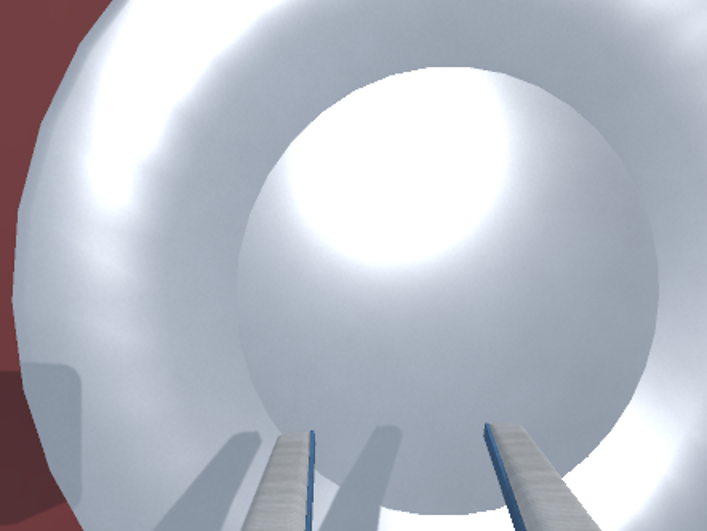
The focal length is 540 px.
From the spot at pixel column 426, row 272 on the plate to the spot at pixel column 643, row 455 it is 9.3 centimetres.
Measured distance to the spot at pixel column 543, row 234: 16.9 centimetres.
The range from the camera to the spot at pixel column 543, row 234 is 16.9 centimetres.
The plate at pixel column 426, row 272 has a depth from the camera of 16.1 centimetres.
